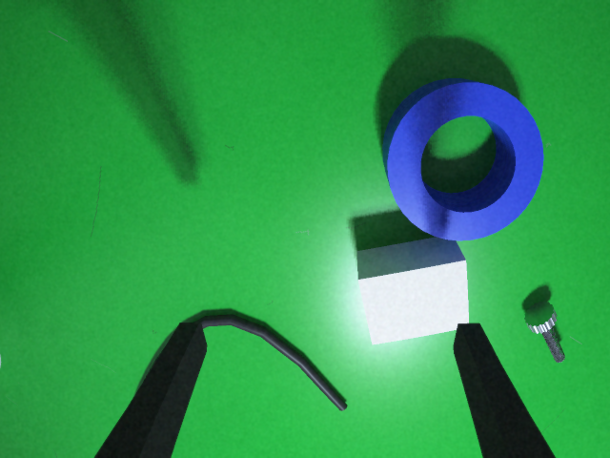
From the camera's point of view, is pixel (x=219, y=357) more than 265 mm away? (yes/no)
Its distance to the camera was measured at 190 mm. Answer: No.
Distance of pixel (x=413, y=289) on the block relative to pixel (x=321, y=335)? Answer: 57 mm.
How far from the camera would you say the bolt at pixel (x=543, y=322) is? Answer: 148 mm.
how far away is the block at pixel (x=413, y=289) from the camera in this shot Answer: 138 mm.
